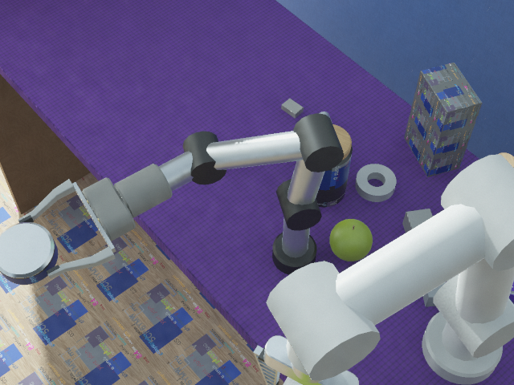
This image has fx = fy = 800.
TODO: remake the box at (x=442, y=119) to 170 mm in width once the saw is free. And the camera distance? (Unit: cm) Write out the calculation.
Actual size ≈ 11.8 cm
Endpoints: (410, 112), (473, 127)
Size in the image = √((473 - 410)² + (127 - 112)²) = 65 px
Depth = focal length × actual size / size in the image = 800 × 11.8 / 65 = 145.2 cm
